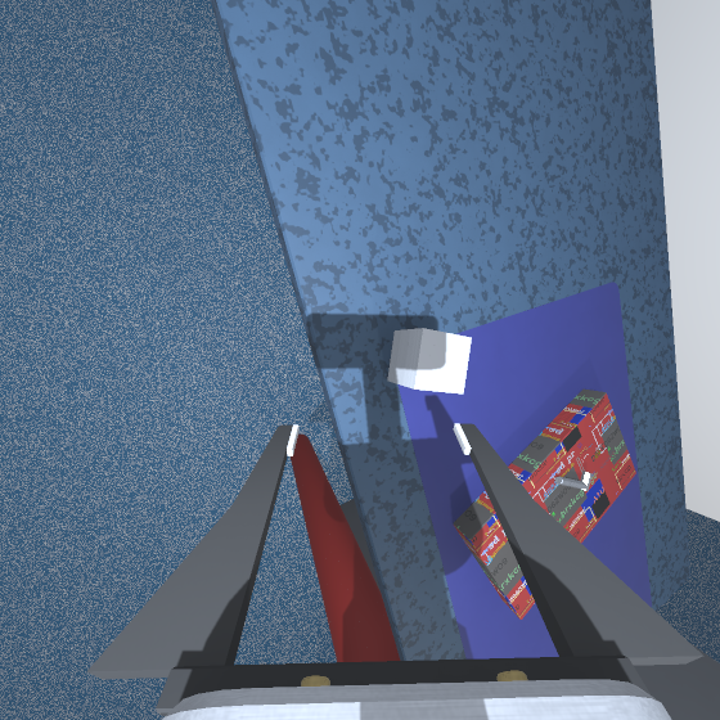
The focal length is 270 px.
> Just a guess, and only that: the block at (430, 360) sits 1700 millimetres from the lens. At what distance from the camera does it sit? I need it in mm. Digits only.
207
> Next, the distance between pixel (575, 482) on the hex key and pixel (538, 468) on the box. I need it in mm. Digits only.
55
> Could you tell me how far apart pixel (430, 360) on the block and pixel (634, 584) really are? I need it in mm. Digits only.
556
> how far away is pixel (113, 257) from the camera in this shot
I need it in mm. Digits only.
856
